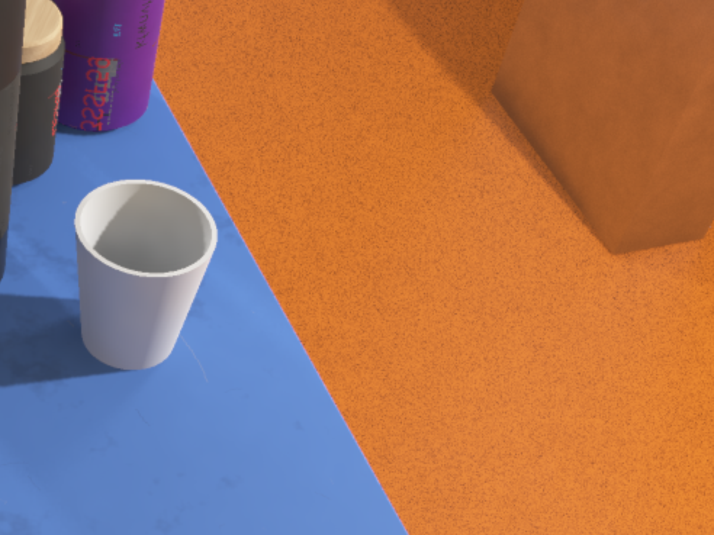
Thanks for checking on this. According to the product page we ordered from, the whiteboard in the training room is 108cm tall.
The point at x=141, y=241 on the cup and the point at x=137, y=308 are 7cm apart.
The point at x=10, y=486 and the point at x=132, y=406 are 9cm apart.
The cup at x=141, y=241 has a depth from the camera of 87cm.
